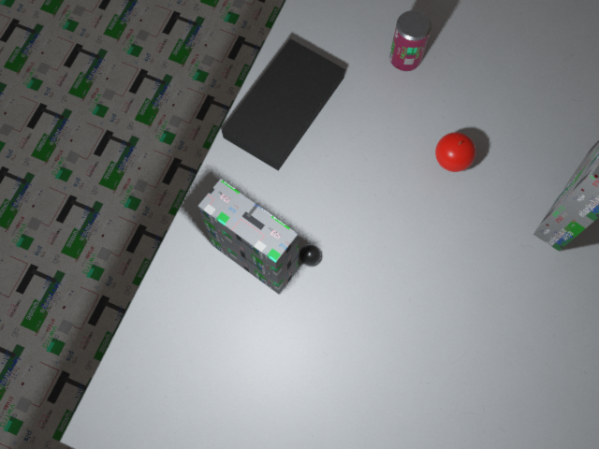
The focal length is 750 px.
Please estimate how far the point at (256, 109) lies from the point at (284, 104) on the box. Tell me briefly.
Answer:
Just about 0.05 m.
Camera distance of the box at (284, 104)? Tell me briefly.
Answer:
1.45 m, roughly.
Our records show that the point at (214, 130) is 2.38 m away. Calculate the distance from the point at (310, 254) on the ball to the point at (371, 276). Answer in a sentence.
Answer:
It comes to 0.12 m.
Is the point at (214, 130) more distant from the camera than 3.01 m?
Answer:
no
